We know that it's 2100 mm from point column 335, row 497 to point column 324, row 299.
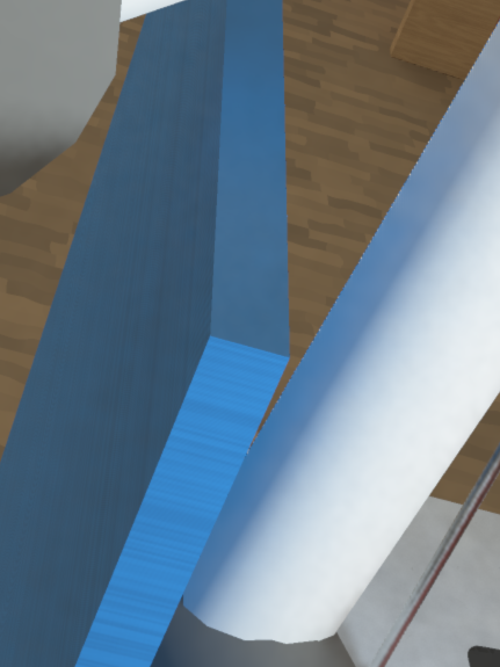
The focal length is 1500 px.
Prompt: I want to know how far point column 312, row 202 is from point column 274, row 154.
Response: 2574 mm

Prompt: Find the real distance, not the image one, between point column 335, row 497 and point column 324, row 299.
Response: 2100 mm

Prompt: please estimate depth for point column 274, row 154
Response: 455 mm

